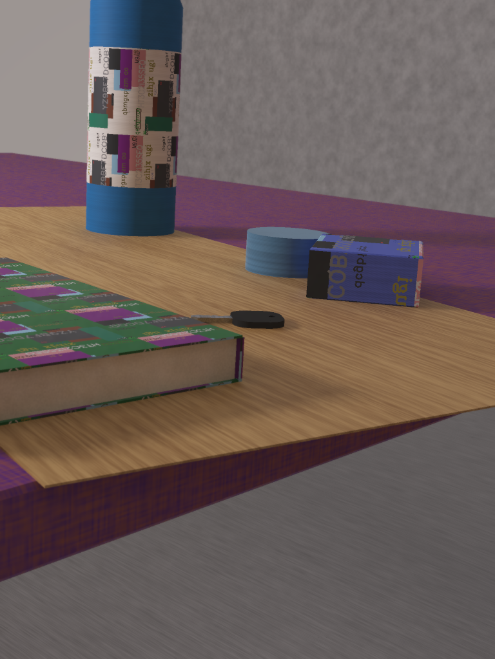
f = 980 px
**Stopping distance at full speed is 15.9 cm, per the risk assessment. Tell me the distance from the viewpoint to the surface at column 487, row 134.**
416.3 cm

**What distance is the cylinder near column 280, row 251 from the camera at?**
65.8 cm

